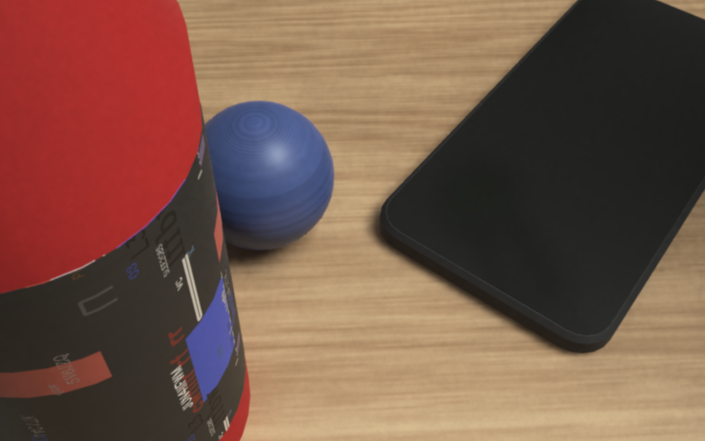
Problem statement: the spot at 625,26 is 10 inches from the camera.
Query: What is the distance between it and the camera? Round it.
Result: 10 inches
